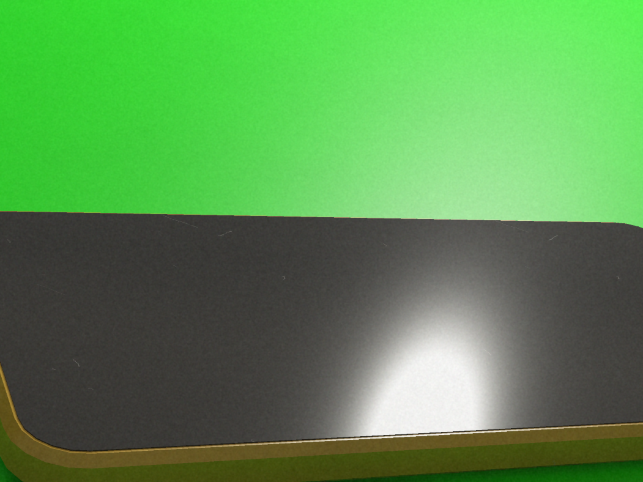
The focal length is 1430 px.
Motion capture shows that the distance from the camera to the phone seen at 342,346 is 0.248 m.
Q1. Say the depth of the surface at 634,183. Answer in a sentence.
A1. It's 0.368 m away.

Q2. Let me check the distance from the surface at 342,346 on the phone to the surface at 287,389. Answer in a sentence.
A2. I get 0.019 m.

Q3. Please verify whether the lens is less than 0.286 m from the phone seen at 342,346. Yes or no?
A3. yes

